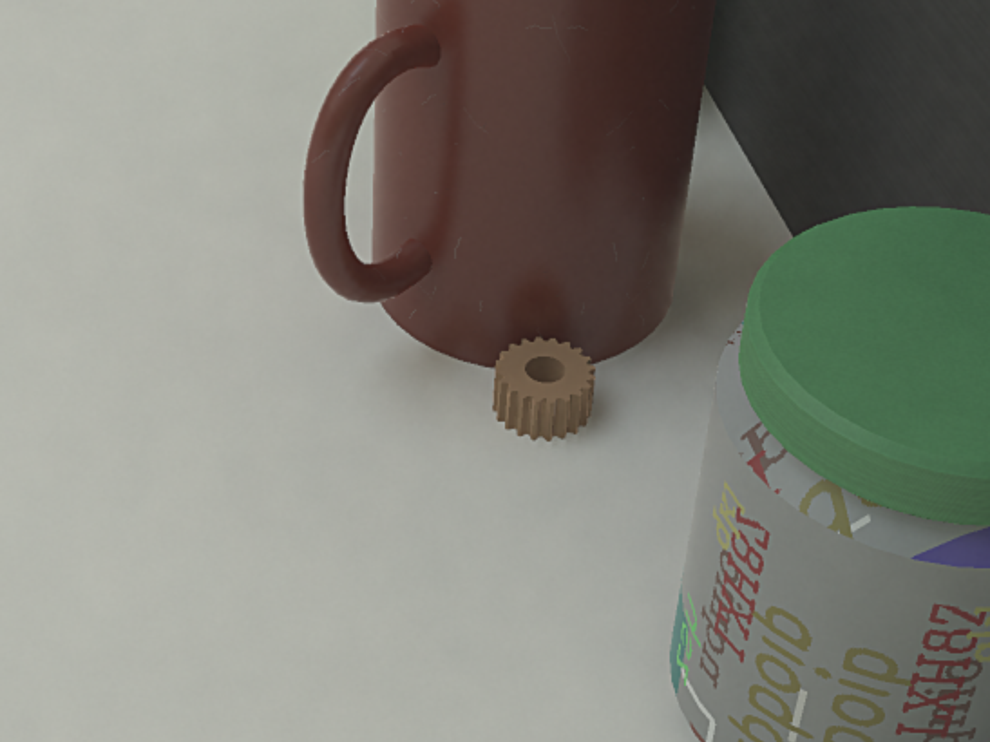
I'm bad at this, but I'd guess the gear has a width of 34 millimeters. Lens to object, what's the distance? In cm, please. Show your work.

True span ≈ 2.4 cm
Opposite edges: (495, 383), (592, 394)
Span in the image = sqrt((592 - 495)^2 + (394 - 383)^2) = 98 px
Focal length ≈ 1960 px
Depth = focal length * true span / span in the image = 1960 * 2.4 / 98 = 48.0 cm
